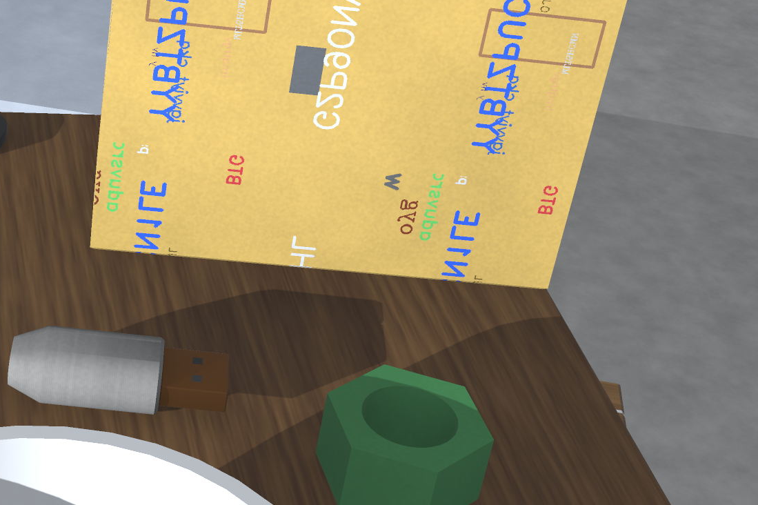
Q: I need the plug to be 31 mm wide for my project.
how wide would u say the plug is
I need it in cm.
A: 1.4 centimetres
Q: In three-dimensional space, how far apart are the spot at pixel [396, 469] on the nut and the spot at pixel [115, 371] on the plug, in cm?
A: 5.3 centimetres
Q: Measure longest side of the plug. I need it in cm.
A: 3.9 centimetres
